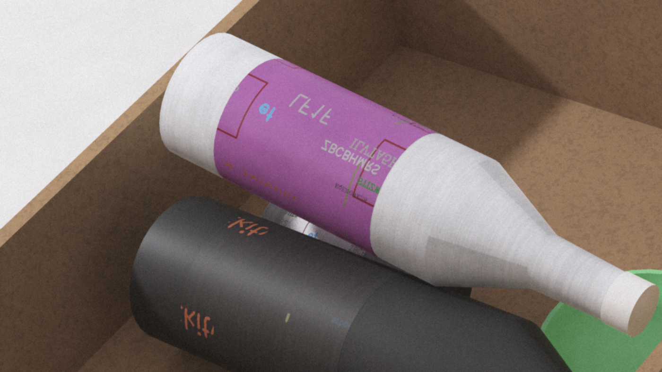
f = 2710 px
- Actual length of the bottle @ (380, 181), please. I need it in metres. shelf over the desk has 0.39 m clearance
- 0.31 m
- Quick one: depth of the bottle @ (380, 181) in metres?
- 1.45 m
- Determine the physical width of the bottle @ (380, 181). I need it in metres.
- 0.08 m
